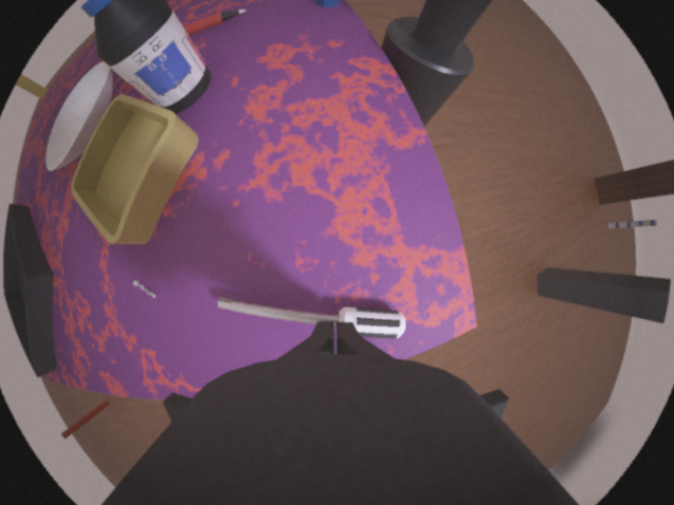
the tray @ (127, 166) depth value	13.1 cm.
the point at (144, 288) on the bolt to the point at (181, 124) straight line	12.9 cm.
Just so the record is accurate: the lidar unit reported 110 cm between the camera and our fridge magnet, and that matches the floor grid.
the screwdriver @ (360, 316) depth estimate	13 cm.
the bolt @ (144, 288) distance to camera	13.3 cm.
